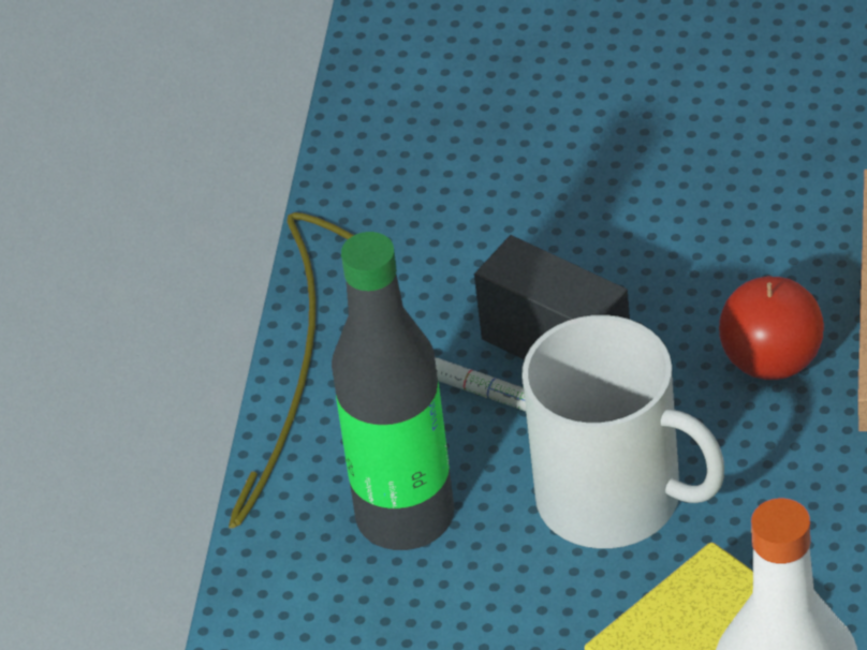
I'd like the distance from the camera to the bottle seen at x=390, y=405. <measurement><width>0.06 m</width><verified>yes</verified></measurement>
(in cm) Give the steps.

Real size = 6.0 cm (your figure)
Edges: (336, 398), (438, 383)
Apparent size = √((438 - 336)² + (398 - 383)²) = 103 px
Focal length ≈ 4500 px
Distance = focal length · real size / apparent size = 4500 · 6.0 / 103 = 262.1 cm
